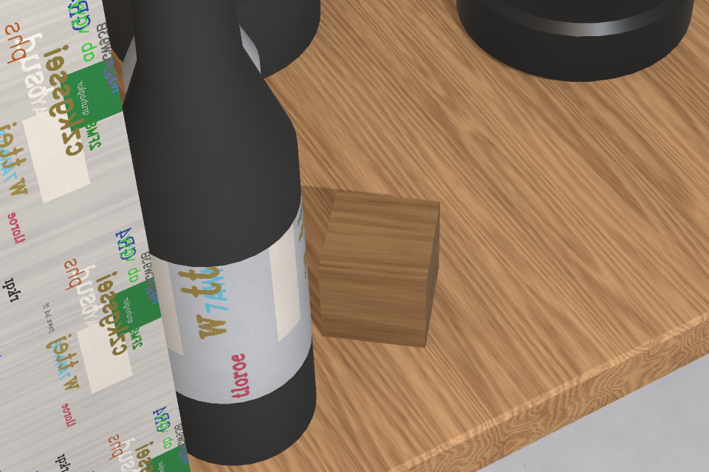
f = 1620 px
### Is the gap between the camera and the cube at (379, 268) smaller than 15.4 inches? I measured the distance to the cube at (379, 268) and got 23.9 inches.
no

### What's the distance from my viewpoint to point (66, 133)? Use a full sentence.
The distance between the lens and point (66, 133) is 15.9 inches.

